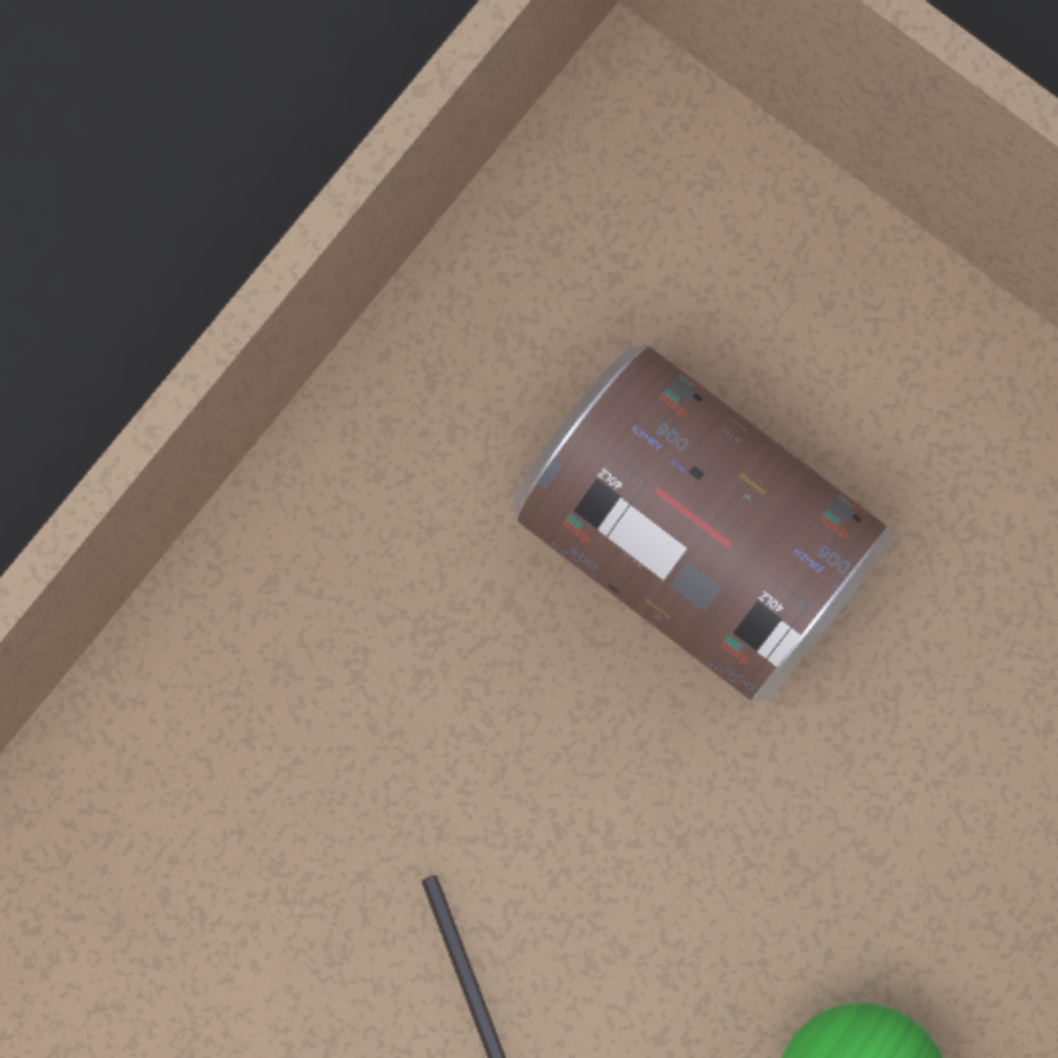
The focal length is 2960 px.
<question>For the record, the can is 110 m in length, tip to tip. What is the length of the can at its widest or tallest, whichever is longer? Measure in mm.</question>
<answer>I think there's been a mix-up: it looks like 109 mm, not 110 m.</answer>
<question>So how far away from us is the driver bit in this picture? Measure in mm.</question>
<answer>1013 mm</answer>
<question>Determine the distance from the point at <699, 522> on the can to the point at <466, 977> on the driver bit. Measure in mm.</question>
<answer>175 mm</answer>
